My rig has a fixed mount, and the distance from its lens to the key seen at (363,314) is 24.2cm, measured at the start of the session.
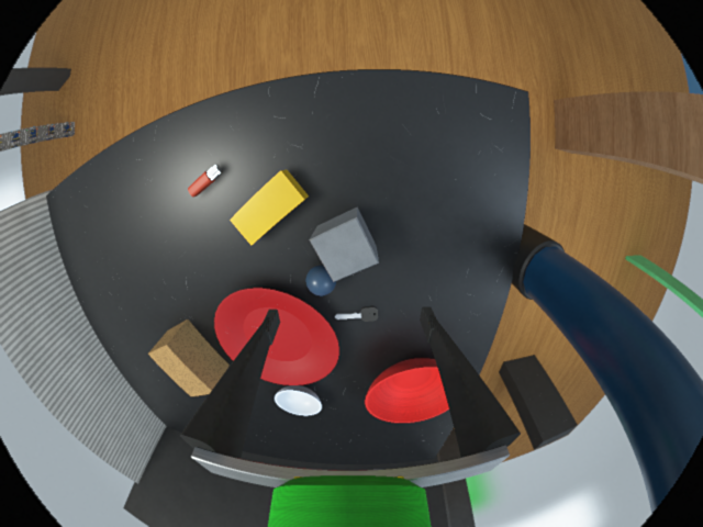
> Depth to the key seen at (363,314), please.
24.2cm
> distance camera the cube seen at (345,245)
17.4cm
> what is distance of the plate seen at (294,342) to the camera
26.2cm
